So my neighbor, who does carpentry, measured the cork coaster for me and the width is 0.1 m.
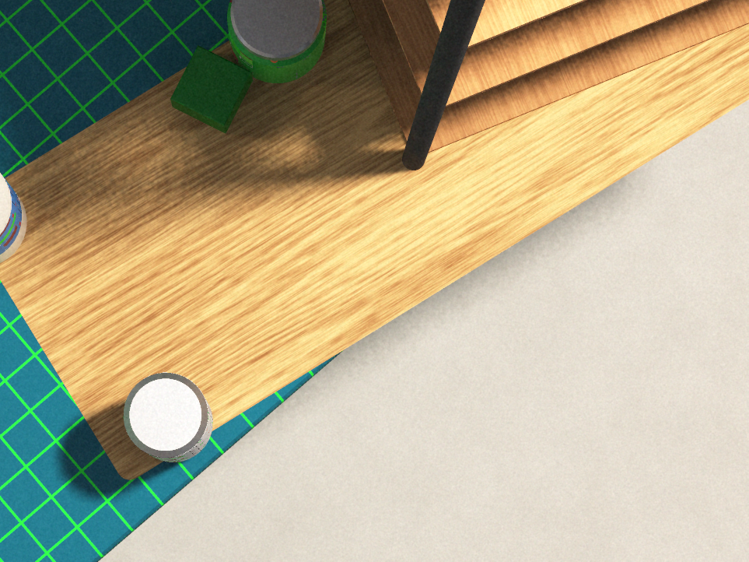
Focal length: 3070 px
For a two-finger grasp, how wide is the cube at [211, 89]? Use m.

0.04

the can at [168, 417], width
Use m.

0.06

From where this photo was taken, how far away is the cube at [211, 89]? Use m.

2.02

